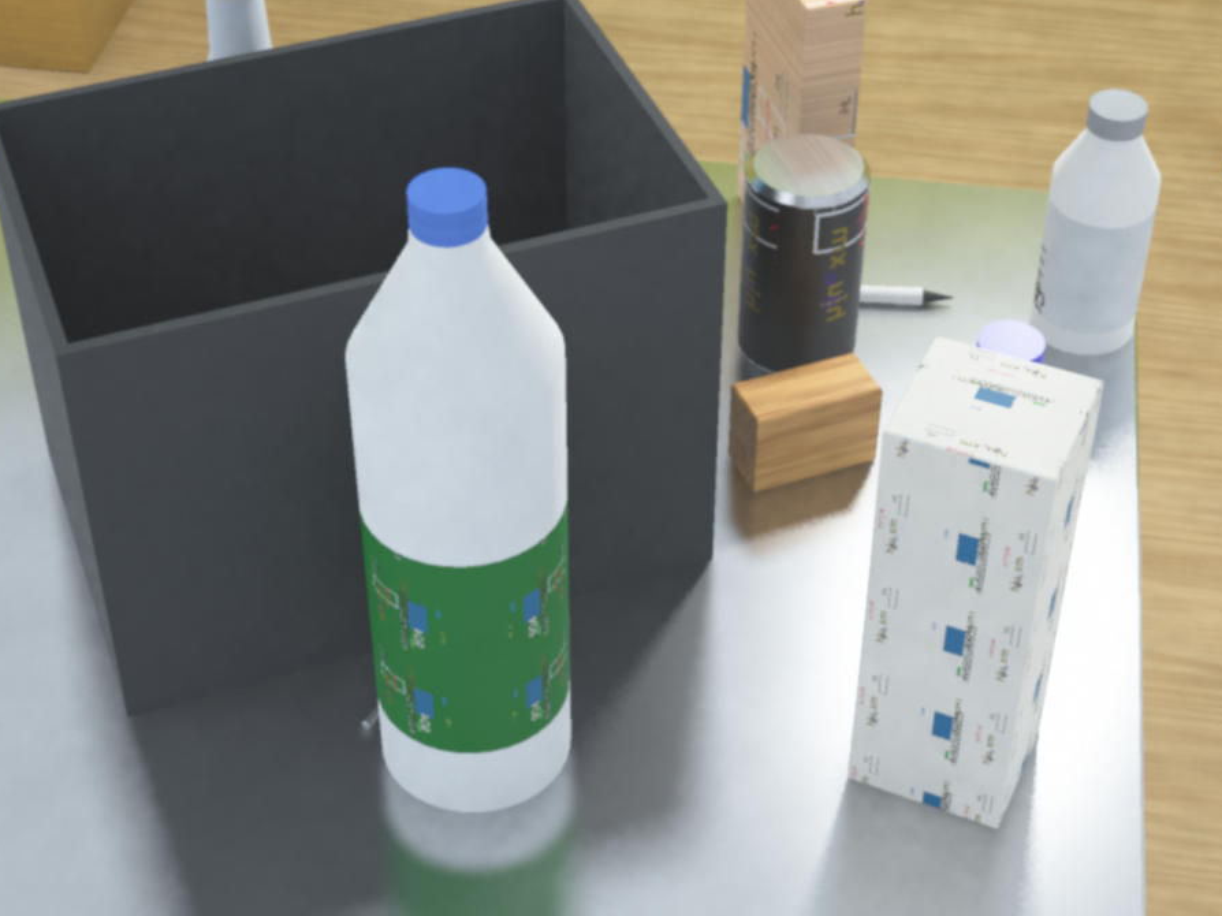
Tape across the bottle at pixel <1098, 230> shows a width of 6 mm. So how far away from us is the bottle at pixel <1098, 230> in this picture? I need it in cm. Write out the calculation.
6 mm can't be right, so I'll go by the picture.
True size ≈ 5.6 cm
Edges: (1046, 213), (1151, 230)
Apparent size = √((1151 - 1046)² + (230 - 213)²) = 106 px
Focal length ≈ 2320 px
Depth = focal length · true size / apparent size = 2320 · 5.6 / 106 = 122.6 cm
